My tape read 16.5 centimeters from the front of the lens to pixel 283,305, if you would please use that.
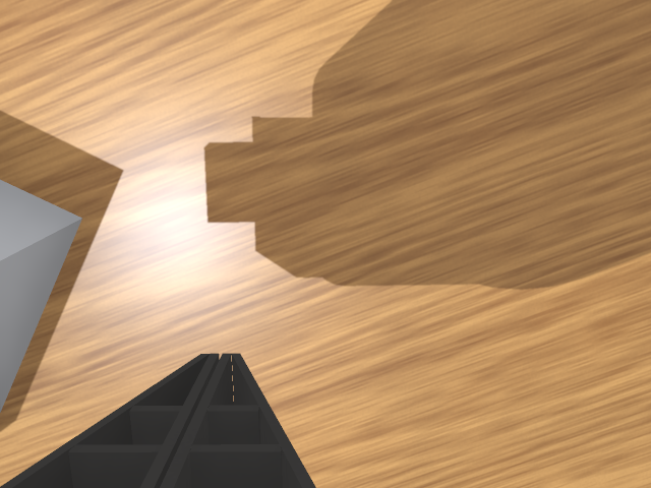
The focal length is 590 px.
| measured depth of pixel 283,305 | 16.5 centimeters |
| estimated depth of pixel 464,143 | 15.5 centimeters |
